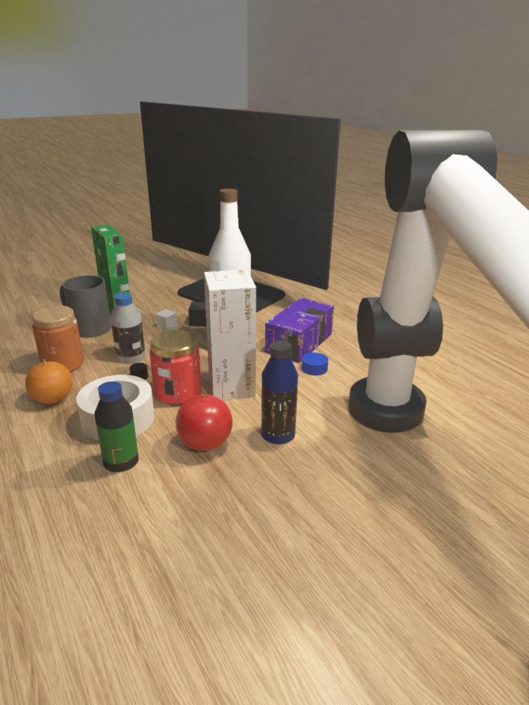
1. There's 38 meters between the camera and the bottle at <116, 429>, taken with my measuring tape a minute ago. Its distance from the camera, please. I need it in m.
Roughly 0.705 meters. The 38 meters figure must have the wrong number or unit.
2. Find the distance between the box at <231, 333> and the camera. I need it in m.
Around 0.838 meters.
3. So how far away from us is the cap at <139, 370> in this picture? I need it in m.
Around 0.936 meters.
